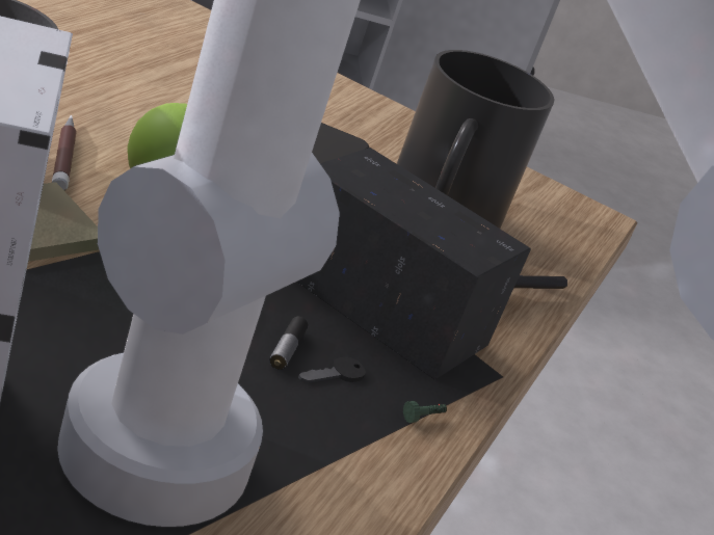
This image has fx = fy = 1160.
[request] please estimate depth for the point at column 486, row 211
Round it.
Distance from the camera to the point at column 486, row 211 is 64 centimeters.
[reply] 64 centimeters
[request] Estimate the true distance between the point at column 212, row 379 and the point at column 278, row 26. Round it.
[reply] 13 centimeters
